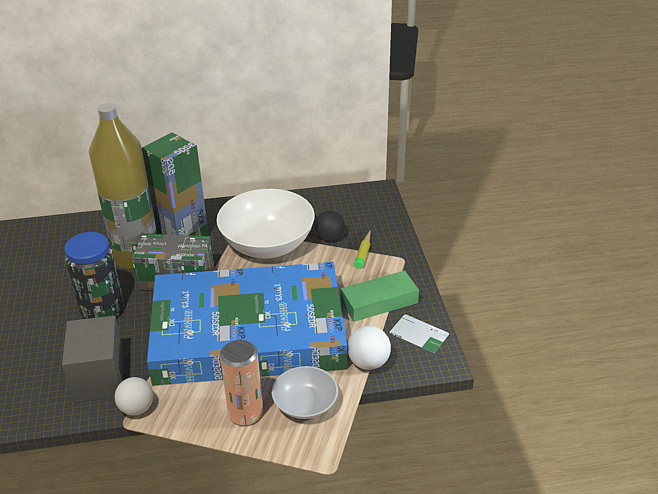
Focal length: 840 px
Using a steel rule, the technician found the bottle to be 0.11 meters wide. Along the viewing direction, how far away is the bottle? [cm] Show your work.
Actual span ≈ 11.0 cm (as stated)
Endpoints: (97, 190), (147, 179)
Span in the image = √((147 - 97)² + (190 - 179)²) = 51 px
Depth = focal length × actual span / span in the image = 840 × 11.0 / 51 = 181.2 cm
